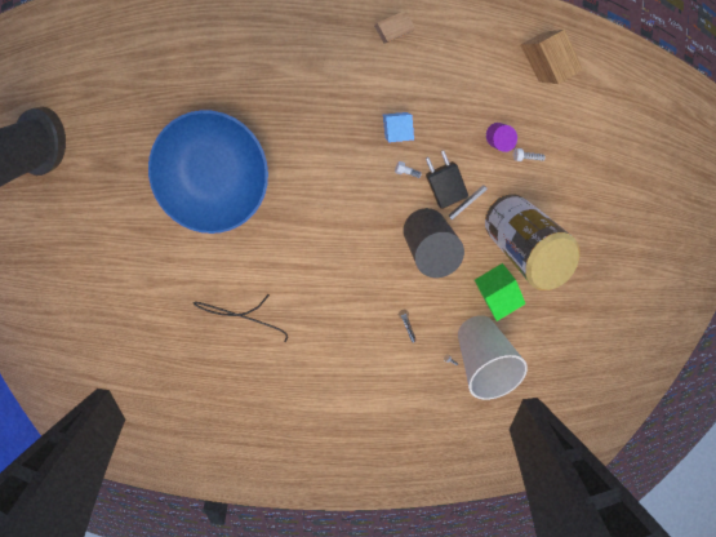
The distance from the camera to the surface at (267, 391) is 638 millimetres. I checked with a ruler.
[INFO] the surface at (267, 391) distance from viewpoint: 638 millimetres
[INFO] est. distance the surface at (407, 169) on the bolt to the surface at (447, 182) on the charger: 54 millimetres
